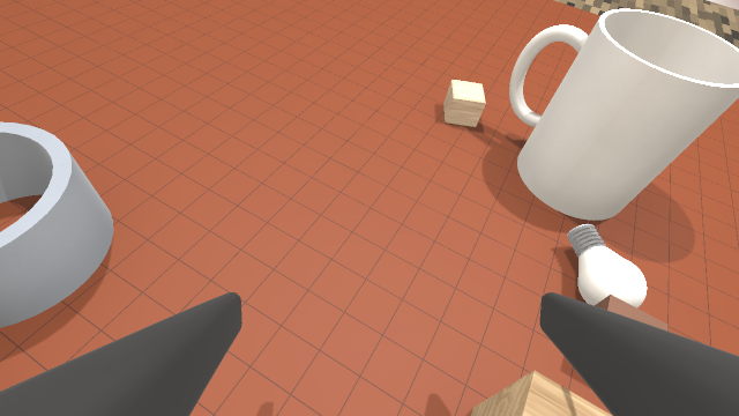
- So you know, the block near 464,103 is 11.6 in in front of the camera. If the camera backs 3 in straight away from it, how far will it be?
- 14.6 in
